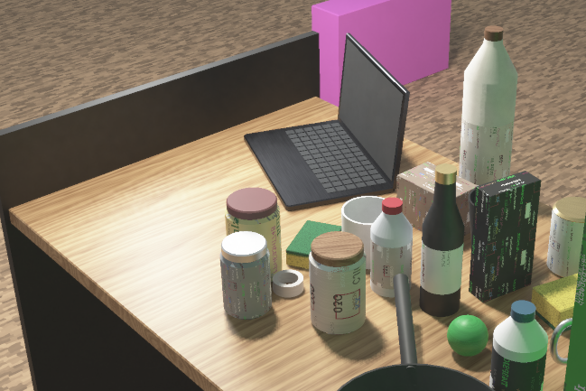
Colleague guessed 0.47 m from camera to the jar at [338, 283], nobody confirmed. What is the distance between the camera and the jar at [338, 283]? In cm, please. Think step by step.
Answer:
Real span ≈ 7.7 cm
Edge pixels: (310, 283), (365, 283)
Apparent span = 365 - 310 = 55 px
Focal length ≈ 1020 px
Distance from the camera = focal length * real span / apparent span = 1020 * 7.7 / 55 = 142.8 cm
